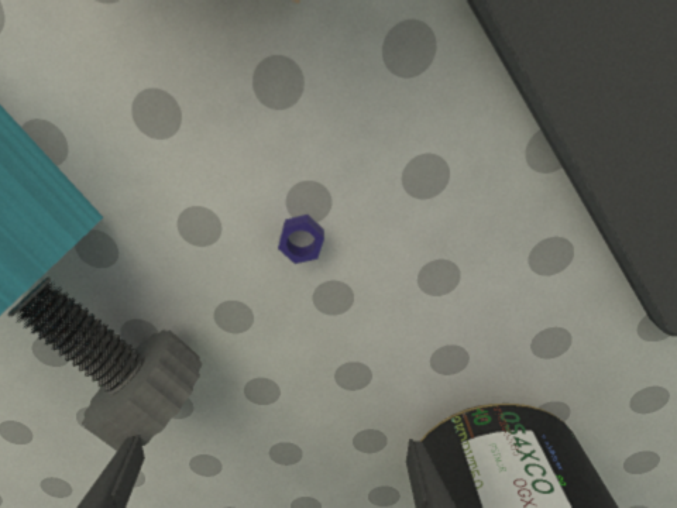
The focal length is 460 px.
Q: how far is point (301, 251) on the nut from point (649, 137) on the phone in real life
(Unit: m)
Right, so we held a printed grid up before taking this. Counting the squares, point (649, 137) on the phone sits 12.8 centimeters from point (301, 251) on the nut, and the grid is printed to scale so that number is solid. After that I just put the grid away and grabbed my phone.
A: 0.128 m
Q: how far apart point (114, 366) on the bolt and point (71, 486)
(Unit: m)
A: Roughly 0.135 m
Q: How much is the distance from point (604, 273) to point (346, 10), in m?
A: Roughly 0.148 m
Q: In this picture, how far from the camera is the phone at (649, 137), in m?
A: Roughly 0.165 m
